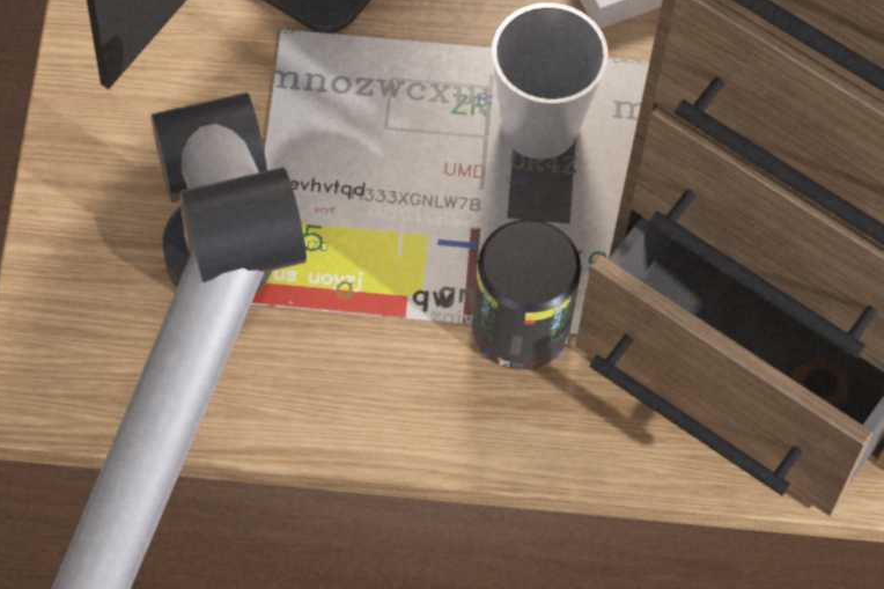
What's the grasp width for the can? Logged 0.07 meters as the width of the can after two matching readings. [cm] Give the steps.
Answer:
Physical size ~ 7.0 cm, as given
Answer: 7.0 cm
